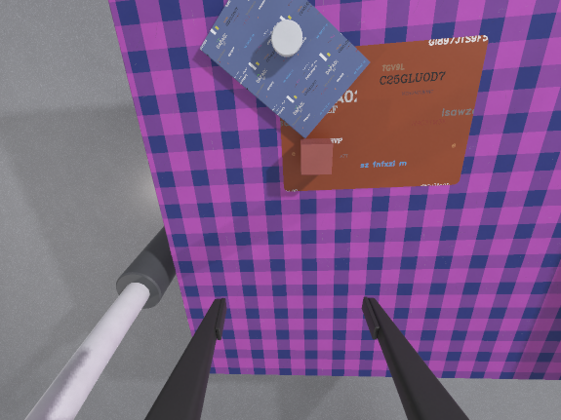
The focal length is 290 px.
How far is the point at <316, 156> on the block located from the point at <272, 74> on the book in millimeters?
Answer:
126 millimeters
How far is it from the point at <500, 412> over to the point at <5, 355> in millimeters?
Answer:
2881 millimeters
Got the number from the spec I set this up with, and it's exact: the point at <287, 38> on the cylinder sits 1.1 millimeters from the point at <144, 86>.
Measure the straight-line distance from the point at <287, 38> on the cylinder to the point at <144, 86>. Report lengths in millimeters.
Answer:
Roughly 218 millimeters. The 1.1 millimeters figure must have the wrong number or unit.
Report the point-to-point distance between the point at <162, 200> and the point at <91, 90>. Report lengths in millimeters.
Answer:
847 millimeters
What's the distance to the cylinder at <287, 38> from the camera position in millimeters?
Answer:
359 millimeters
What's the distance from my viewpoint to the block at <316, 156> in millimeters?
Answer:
411 millimeters
